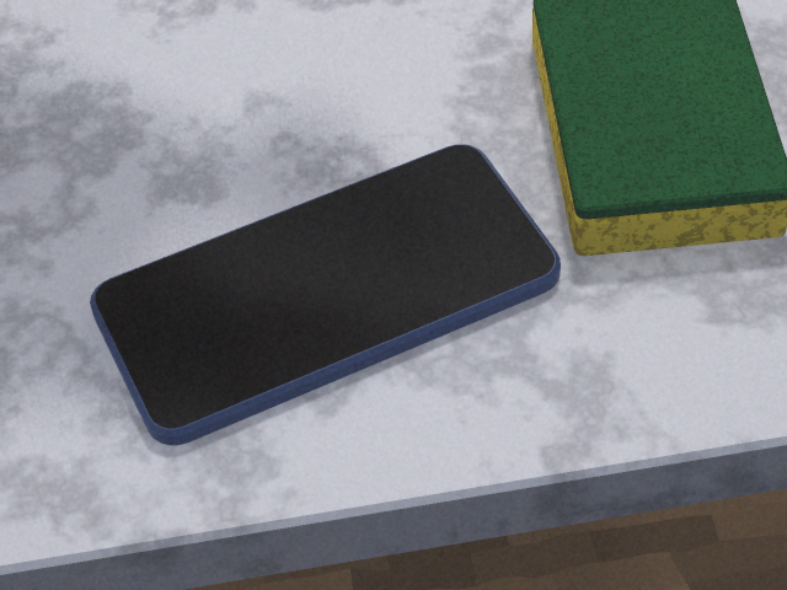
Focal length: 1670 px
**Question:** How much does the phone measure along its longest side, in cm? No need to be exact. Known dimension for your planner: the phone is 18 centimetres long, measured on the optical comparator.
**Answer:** 18 centimetres

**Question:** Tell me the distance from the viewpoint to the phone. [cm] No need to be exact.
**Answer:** 68 centimetres

